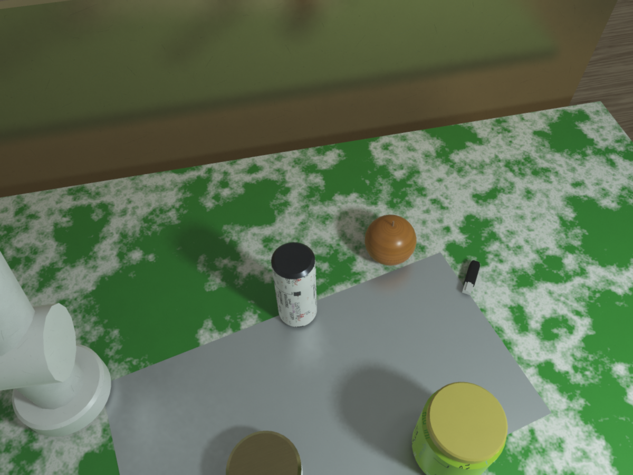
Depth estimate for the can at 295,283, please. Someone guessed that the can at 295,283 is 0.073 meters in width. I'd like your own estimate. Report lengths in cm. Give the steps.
Real size: about 5.0 cm
Opposite edges: (274, 285), (315, 283)
Size in pixels = sqrt((315 - 274)^2 + (285 - 283)^2) = 41 px
Focal length: about 540 px
Depth = focal length * real size / size in pixels = 540 * 5.0 / 41 = 65.9 cm
